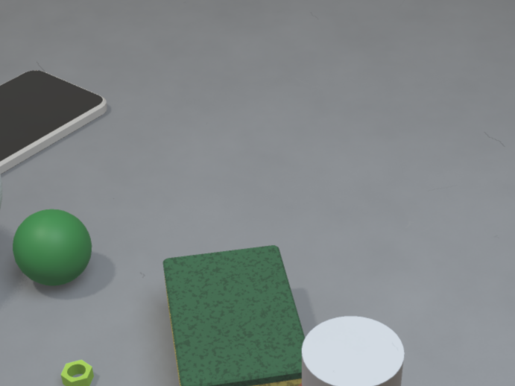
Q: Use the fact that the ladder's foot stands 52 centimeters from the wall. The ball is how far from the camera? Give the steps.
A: Physical size ≈ 3.9 cm
Endpoints: (13, 247), (91, 247)
Size in pixels = 91 - 13 = 78 px
Focal length ≈ 970 px
Distance from the camera = focal length * physical size / size in pixels = 970 * 3.9 / 78 = 48.5 cm
